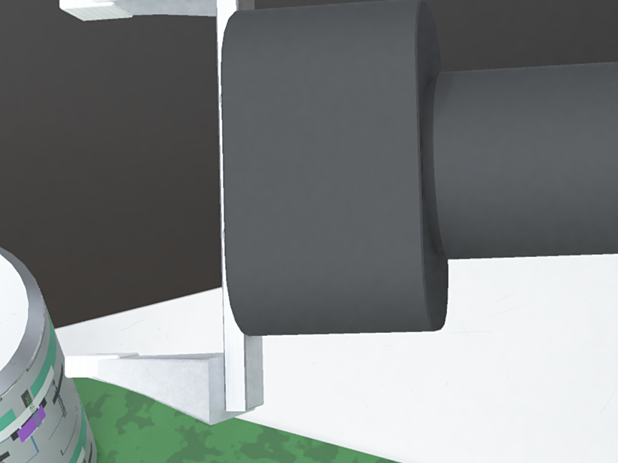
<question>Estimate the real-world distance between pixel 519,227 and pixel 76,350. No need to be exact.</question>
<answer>27 cm</answer>
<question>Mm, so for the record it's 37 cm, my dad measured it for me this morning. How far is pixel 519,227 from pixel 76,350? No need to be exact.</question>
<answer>37 cm</answer>
